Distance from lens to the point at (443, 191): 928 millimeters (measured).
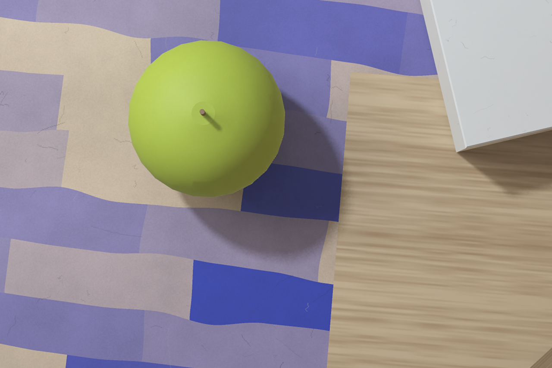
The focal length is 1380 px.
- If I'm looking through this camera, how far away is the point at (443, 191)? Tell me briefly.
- Based on your figure, 928 millimeters.
